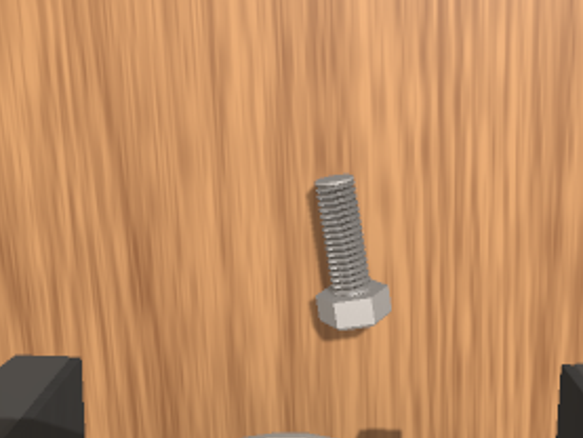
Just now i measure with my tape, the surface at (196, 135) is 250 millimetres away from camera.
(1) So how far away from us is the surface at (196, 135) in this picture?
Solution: 250 millimetres
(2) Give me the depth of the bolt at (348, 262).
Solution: roughly 241 millimetres
